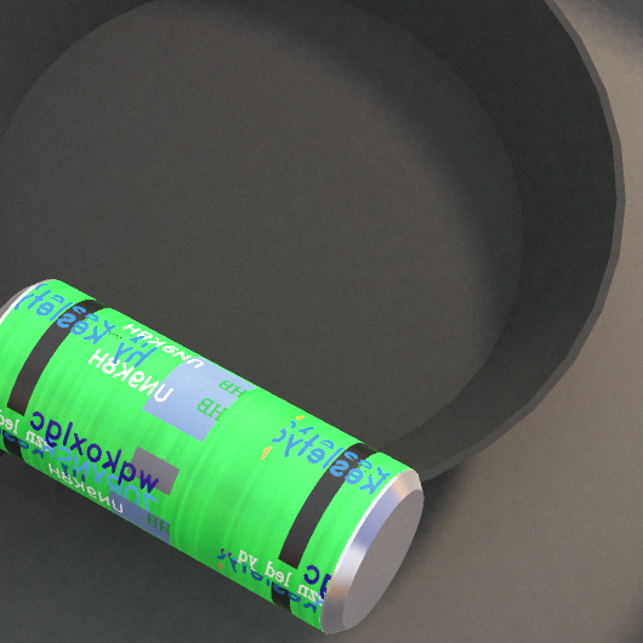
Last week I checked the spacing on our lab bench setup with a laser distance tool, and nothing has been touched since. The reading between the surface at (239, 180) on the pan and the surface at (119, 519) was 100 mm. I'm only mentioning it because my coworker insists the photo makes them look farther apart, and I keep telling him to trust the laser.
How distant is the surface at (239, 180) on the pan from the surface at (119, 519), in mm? 100 mm.
